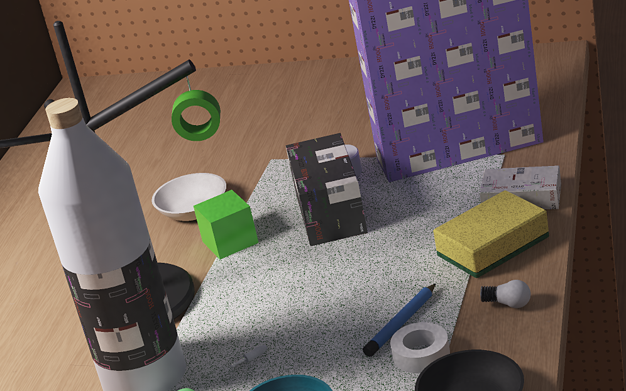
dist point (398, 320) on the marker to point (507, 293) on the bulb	0.11 m
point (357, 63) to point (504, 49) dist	0.39 m
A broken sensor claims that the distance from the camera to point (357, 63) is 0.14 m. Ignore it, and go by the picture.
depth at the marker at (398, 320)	1.39 m
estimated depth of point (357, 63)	1.95 m
